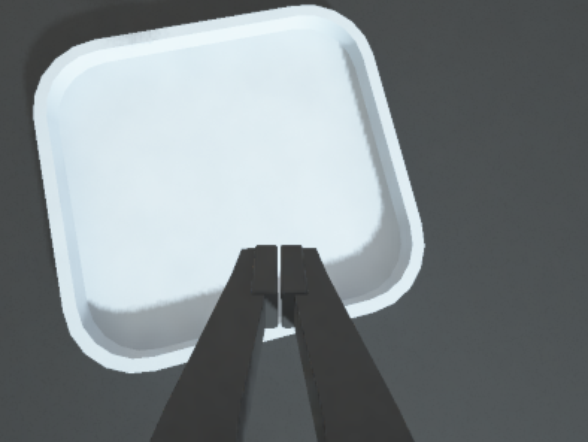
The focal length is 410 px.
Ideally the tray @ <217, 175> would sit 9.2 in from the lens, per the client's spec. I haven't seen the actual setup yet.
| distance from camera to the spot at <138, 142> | 9.8 in |
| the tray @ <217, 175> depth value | 10.1 in |
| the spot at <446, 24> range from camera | 11.3 in |
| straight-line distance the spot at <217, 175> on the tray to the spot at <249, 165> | 0.9 in |
